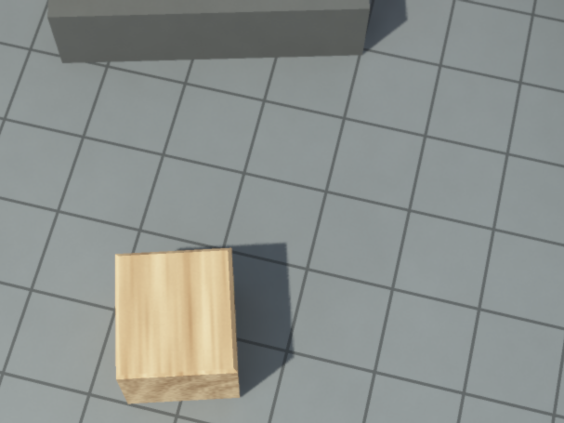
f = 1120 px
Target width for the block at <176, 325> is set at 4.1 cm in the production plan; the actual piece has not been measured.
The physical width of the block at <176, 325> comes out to 3.3 cm.
